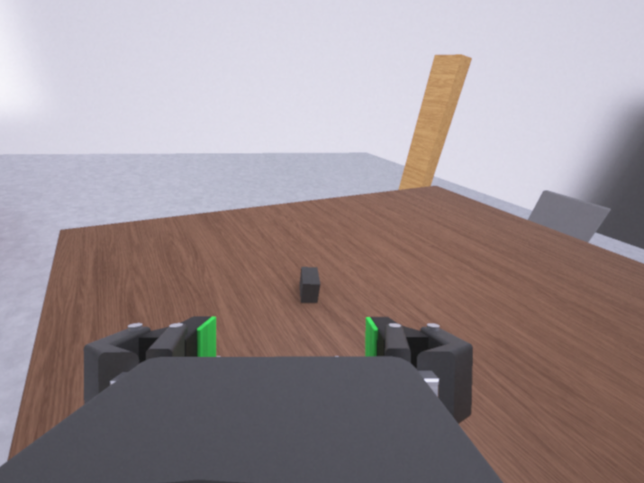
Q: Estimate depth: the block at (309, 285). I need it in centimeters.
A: 37 cm
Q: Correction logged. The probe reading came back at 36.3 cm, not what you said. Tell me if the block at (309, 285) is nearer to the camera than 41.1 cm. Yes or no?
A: Yes
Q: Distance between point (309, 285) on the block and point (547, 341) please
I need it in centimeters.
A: 33.2 cm
